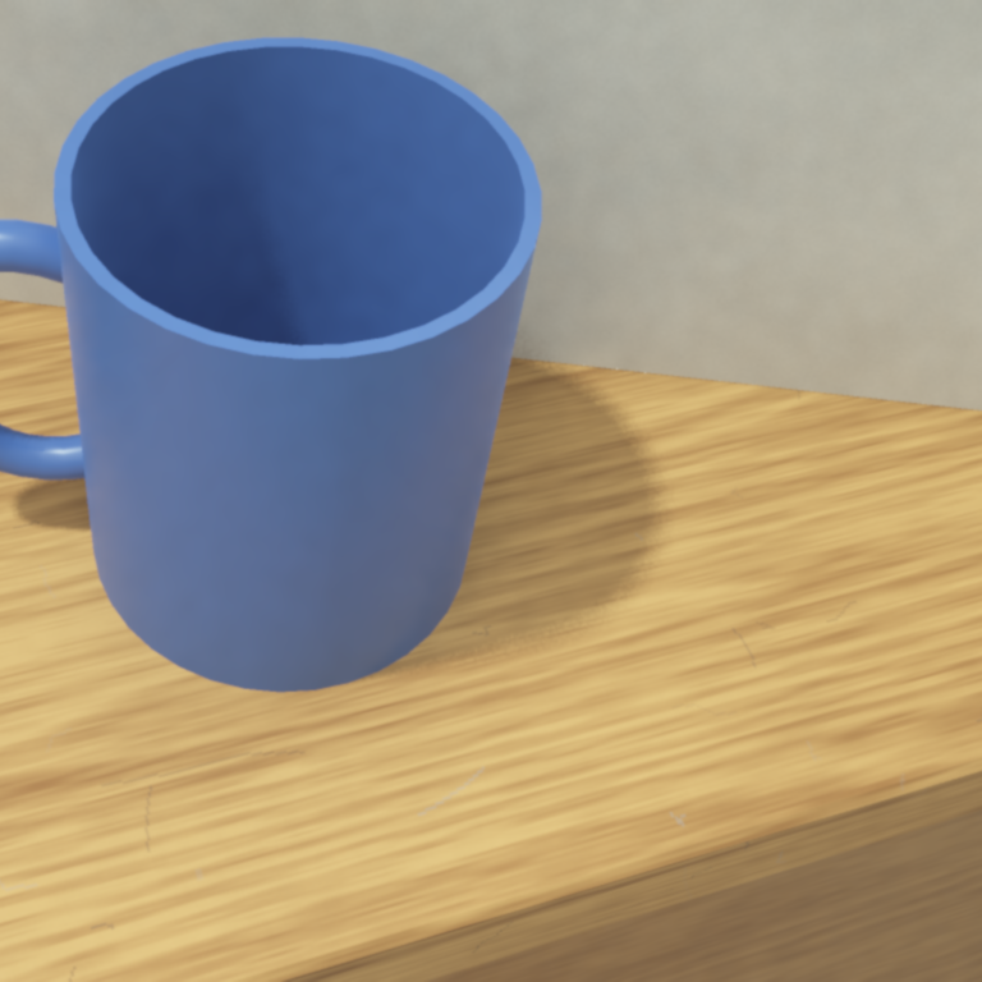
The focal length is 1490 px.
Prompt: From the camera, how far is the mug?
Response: Looks like 0.259 meters.

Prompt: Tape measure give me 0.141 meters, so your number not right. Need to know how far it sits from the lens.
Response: It's 0.141 meters.

